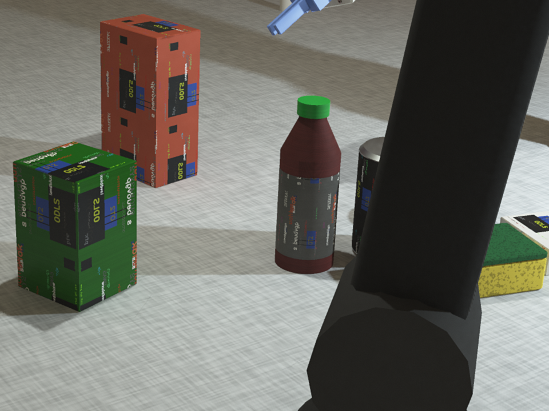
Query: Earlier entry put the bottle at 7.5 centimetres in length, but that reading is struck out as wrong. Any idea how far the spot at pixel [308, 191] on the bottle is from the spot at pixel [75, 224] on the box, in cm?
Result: 21.9 centimetres
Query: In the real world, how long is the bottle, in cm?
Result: 16.8 centimetres
